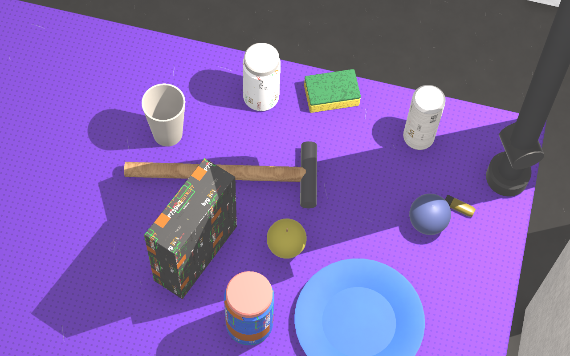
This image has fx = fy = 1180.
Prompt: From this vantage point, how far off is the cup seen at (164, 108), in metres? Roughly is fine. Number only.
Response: 2

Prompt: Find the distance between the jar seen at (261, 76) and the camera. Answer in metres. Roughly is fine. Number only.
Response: 1.9

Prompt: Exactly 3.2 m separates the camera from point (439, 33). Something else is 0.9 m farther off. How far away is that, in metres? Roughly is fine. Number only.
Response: 4.1

